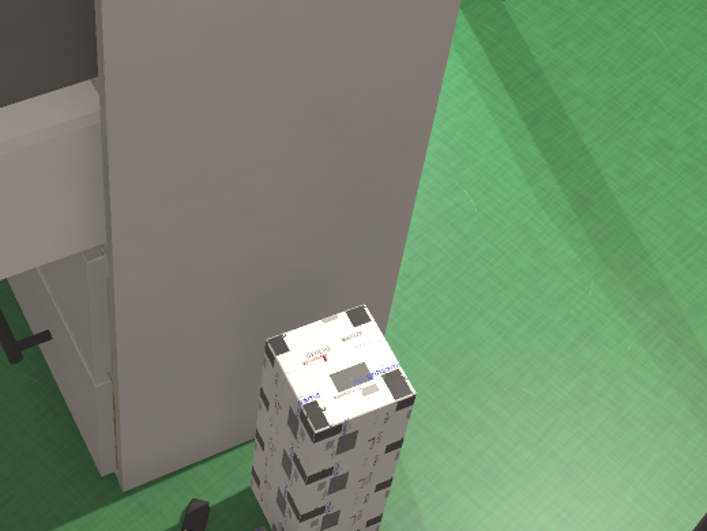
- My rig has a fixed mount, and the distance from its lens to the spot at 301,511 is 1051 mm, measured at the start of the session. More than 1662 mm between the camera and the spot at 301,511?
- No.
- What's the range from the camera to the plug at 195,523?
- Around 1134 mm.
